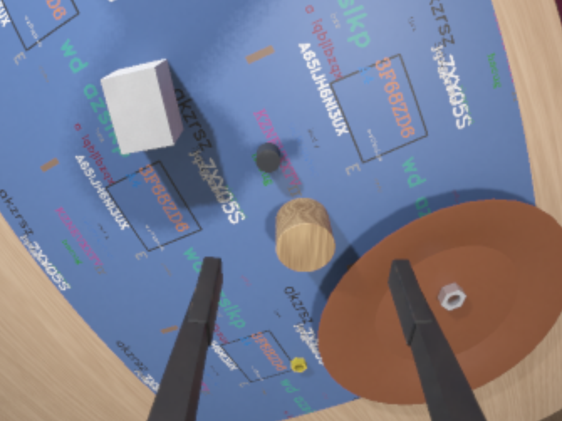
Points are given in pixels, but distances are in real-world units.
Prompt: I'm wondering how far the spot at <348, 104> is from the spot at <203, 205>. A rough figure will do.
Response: Roughly 5 inches.

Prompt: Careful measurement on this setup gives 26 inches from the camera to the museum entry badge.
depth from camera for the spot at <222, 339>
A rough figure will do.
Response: Roughly 14 inches.

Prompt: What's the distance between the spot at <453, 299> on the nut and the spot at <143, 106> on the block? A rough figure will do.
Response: Roughly 11 inches.

